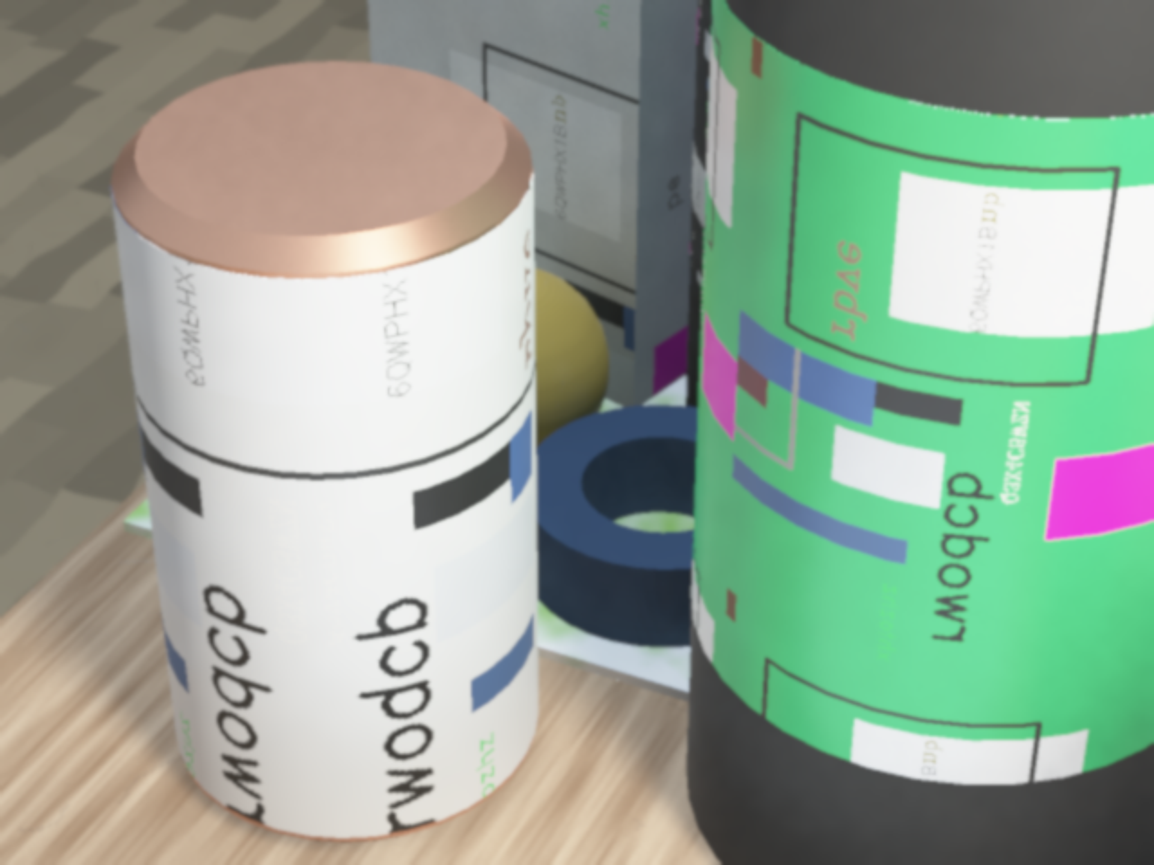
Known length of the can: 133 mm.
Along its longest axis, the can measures 133 mm.
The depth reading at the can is 383 mm.
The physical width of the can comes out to 64 mm.
